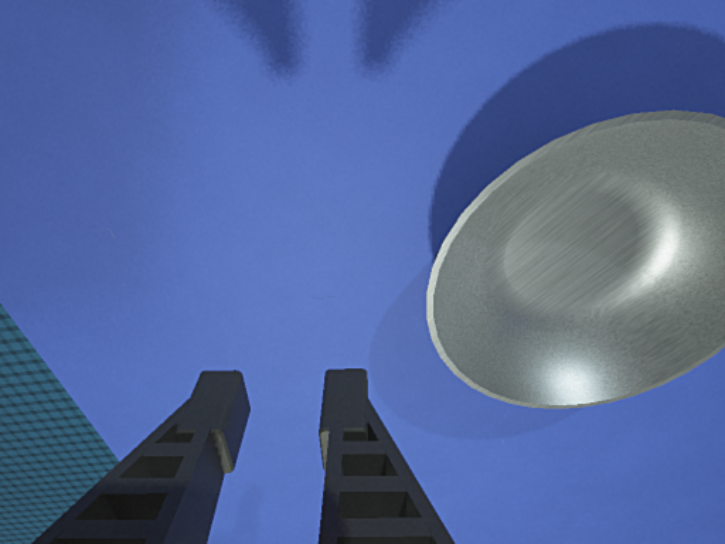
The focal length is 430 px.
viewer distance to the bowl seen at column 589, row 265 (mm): 221
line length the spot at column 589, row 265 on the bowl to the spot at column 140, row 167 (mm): 220
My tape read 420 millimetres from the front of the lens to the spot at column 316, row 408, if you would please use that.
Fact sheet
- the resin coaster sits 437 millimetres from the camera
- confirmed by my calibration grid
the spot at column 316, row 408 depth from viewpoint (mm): 420
